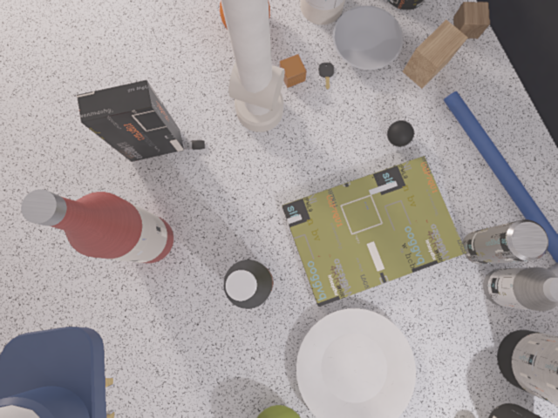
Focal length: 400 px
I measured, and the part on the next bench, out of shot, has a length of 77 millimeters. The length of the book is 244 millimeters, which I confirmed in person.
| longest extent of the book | 244 millimeters |
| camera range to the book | 626 millimeters |
